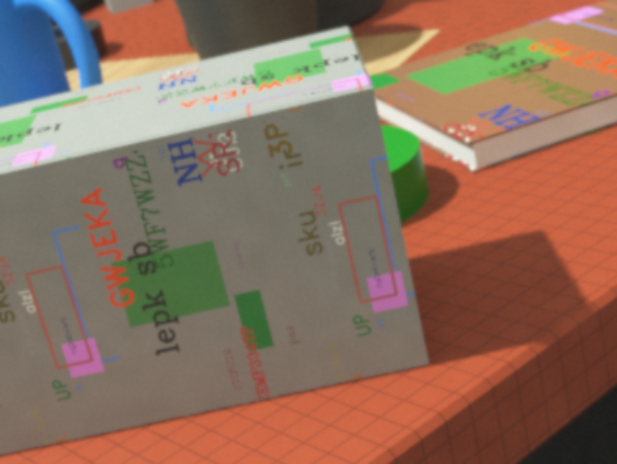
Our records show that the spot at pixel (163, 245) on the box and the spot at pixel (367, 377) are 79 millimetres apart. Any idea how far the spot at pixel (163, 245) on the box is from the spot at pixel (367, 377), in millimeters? 79
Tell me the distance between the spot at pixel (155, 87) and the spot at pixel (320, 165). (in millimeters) 78
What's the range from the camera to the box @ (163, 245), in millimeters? 373
